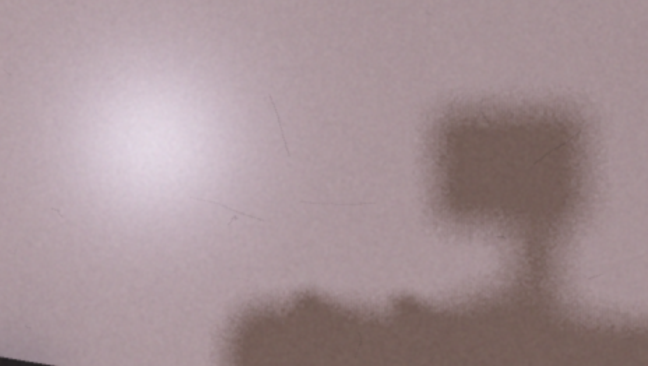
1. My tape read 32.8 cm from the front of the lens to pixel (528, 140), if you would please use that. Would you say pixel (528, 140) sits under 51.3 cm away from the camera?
yep
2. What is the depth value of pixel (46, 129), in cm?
31.6 cm
